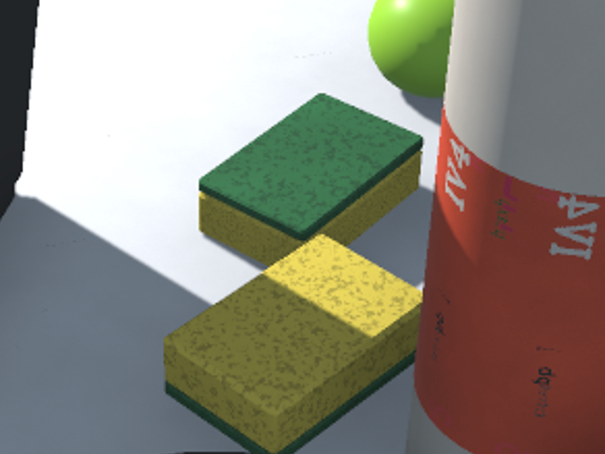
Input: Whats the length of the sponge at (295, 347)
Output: around 0.093 m
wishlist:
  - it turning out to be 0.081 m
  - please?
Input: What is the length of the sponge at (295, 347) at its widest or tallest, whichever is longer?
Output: I'd say 0.093 m.
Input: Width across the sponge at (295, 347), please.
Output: Somewhere near 0.063 m.
